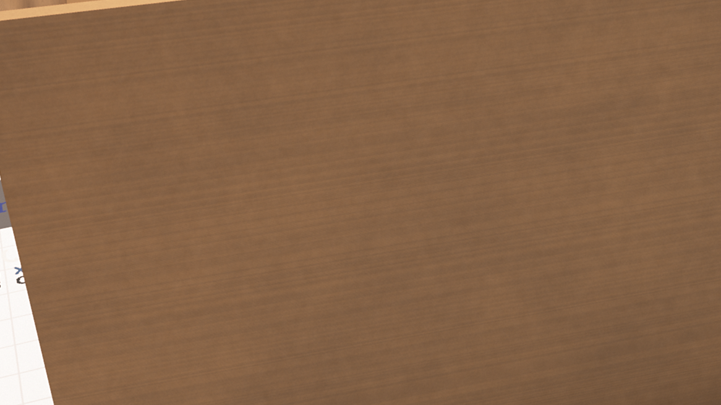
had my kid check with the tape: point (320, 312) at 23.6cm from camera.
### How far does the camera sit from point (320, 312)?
23.6cm

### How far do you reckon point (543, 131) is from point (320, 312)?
6.3cm

